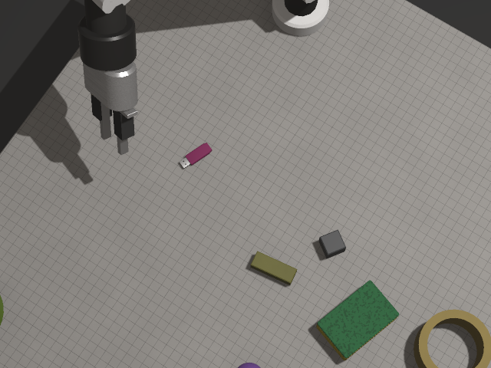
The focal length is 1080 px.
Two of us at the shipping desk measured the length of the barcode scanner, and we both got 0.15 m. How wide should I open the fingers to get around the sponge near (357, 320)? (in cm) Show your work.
Depth ≈ 147.8 cm
Opposite edges: (342, 302), (372, 338)
Apparent size = √((372 − 342)² + (338 − 302)²) = 47 px
Actual size = depth × apparent size / focal length = 147.8 × 47 / 1080 = 6.4 cm
